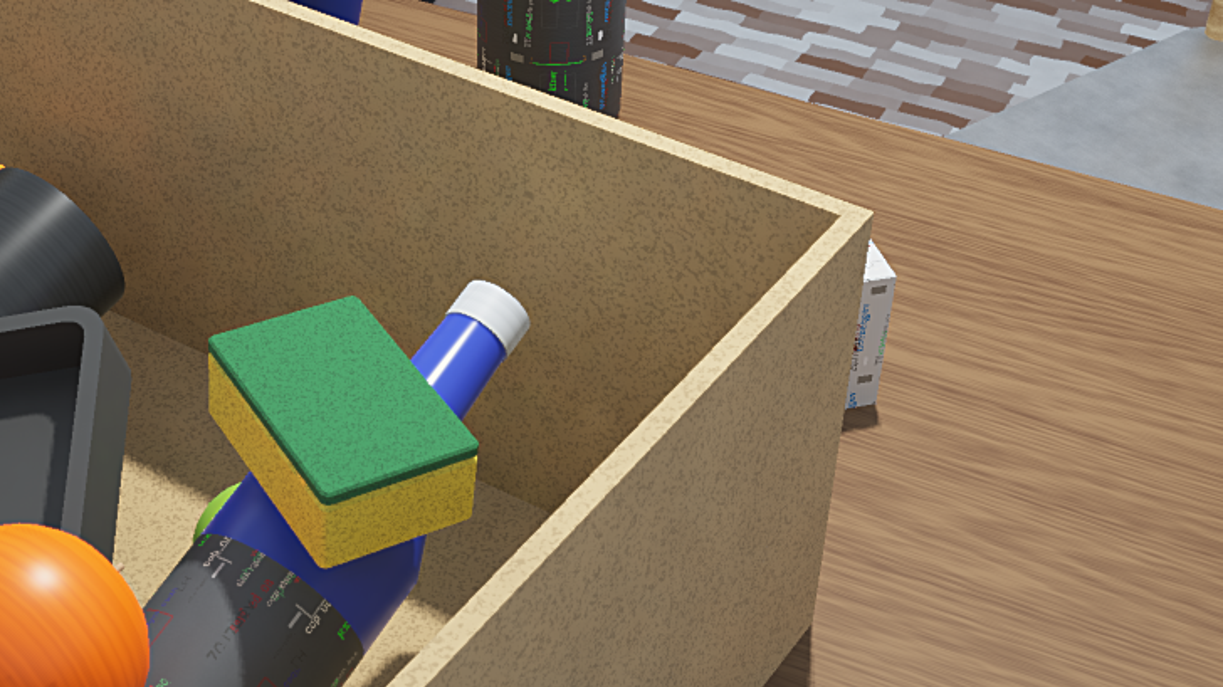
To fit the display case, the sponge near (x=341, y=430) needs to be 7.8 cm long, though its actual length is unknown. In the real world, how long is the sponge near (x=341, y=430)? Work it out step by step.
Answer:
Distance ≈ 74.5 cm
Edge pixels: (267, 320), (420, 535)
Apparent size = √((420 - 267)² + (535 - 320)²) = 264 px
Focal length ≈ 2080 px
Actual size = distance · apparent size / focal length = 74.5 · 264 / 2080 = 9.5 cm
